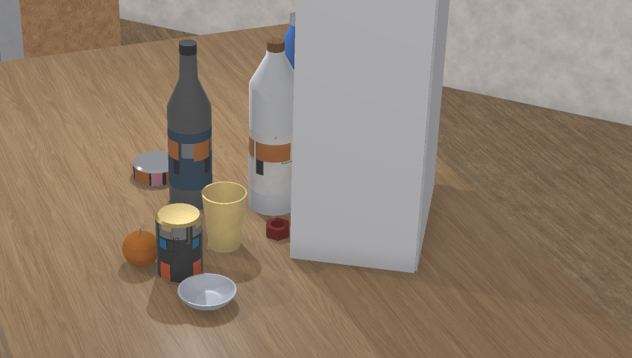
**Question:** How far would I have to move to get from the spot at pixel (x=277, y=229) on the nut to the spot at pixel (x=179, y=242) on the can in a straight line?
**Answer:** 0.22m

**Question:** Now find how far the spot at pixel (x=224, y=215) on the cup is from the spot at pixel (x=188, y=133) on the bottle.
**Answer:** 0.18m

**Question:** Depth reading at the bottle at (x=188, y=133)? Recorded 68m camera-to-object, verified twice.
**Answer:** About 2.14m, going by the photo. Is 68m a typo?

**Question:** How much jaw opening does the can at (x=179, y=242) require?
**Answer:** 0.07m

